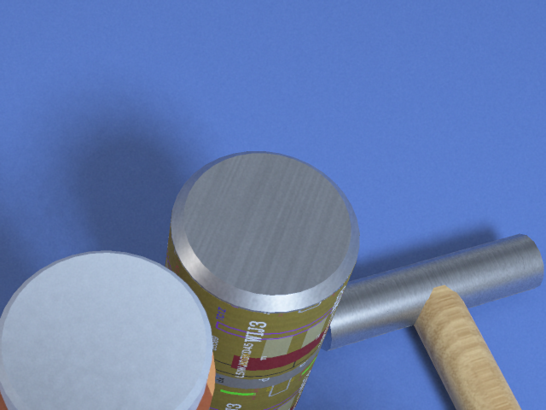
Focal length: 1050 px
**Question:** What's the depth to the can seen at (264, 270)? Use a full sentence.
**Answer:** Measured from the camera, the can seen at (264, 270) is 34.7 cm away.

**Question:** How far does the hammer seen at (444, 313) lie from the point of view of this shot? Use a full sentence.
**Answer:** The scene depth at the hammer seen at (444, 313) is 46.3 cm.

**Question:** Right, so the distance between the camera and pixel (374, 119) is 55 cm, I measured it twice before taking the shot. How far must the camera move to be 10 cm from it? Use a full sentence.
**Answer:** It works out to 45 cm.

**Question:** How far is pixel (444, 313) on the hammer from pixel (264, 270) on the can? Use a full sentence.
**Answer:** As the crow flies, pixel (444, 313) on the hammer to pixel (264, 270) on the can is 14.1 cm.

